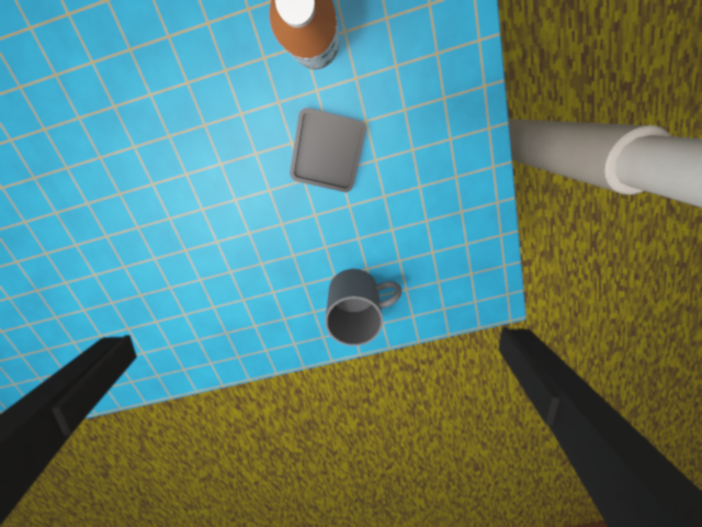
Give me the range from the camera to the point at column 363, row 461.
194.5 centimetres
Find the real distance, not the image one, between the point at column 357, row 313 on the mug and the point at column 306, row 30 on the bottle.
39.8 centimetres
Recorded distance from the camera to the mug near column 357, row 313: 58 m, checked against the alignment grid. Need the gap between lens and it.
Roughly 58 centimetres. The 58 m figure must have the wrong number or unit.
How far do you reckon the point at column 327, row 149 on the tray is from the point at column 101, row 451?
227.4 centimetres
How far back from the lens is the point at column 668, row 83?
120.9 centimetres
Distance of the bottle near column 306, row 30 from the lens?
30.8 centimetres
